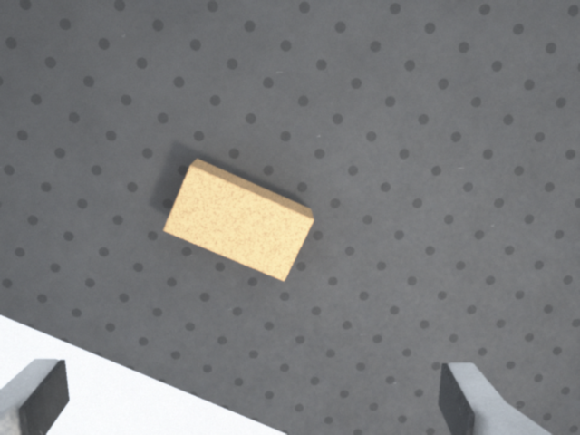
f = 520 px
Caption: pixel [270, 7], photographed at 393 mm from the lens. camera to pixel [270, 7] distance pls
393 mm
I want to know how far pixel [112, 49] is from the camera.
397 mm
